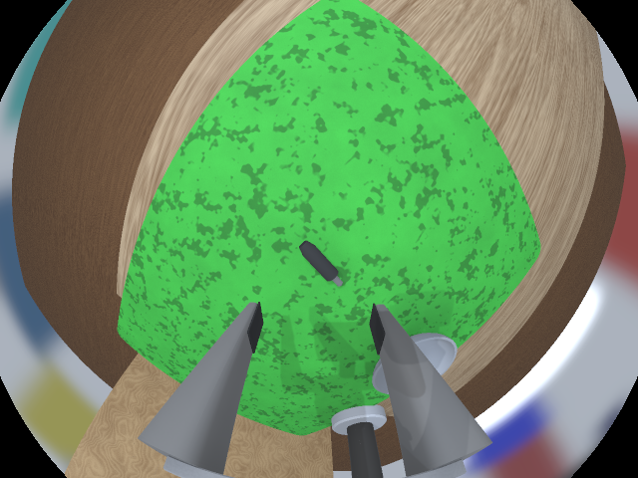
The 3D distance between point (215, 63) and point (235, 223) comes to 141 millimetres.
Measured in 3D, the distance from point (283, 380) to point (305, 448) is 420 millimetres.
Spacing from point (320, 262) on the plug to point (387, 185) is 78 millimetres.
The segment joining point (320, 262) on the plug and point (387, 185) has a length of 78 millimetres.
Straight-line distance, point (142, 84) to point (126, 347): 2299 millimetres.
